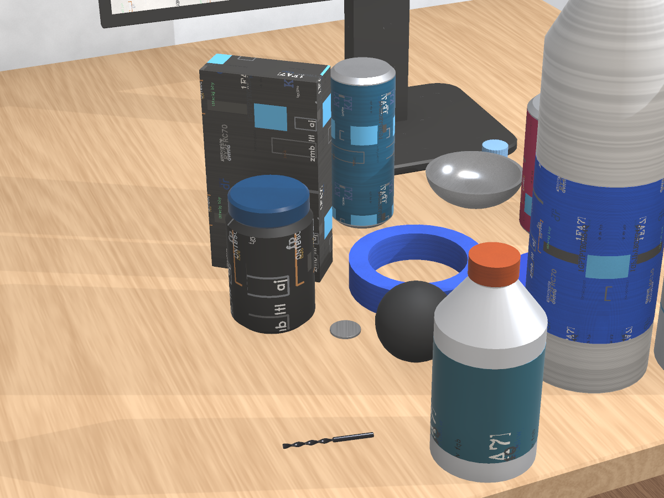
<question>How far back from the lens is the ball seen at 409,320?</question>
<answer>33.6 in from the camera.</answer>
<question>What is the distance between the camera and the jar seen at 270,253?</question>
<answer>The depth is 34.7 in.</answer>
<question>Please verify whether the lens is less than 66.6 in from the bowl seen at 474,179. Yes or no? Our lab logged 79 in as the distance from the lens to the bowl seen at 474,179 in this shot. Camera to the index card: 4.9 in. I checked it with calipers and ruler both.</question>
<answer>no</answer>
